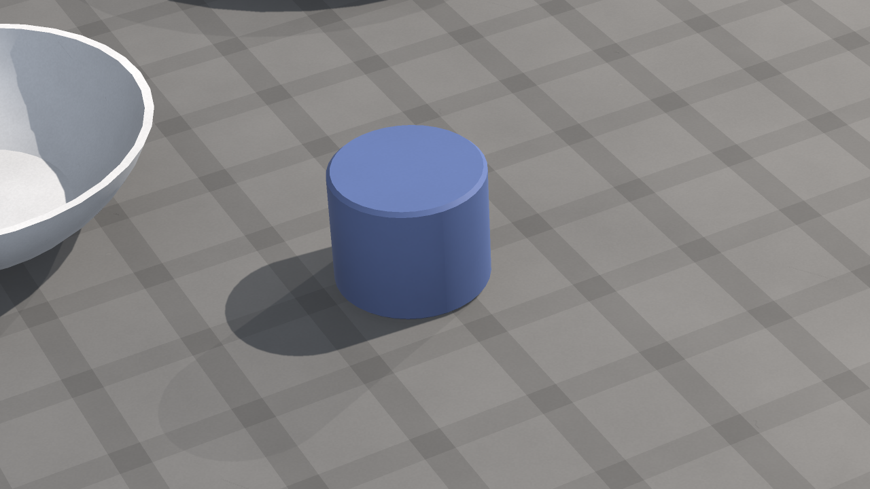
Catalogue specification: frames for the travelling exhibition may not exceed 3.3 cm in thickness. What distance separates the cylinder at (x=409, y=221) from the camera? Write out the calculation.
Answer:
Actual size ≈ 4.8 cm
Endpoints: (329, 225), (488, 218)
Apparent size = √((488 - 329)² + (225 - 218)²) = 159 px
Focal length ≈ 2240 px
Depth = focal length · actual size / apparent size = 2240 · 4.8 / 159 = 67.6 cm
